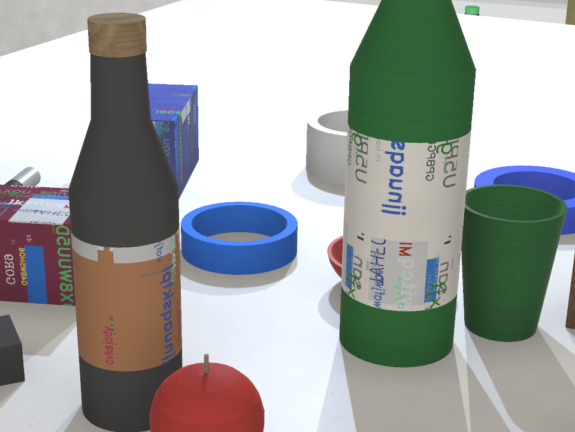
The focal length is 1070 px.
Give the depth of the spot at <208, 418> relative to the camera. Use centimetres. 54.1
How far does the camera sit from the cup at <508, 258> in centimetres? 68.8
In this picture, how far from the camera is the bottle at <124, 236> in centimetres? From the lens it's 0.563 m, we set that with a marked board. 56.3
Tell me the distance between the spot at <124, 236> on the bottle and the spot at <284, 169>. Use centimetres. 48.2
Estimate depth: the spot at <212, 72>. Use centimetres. 138.2
